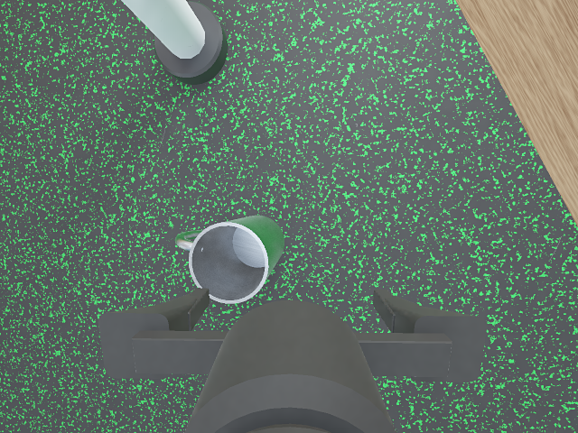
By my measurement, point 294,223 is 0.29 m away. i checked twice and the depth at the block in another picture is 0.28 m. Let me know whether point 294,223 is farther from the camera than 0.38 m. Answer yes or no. no
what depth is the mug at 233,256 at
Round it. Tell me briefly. Depth: 0.29 m.
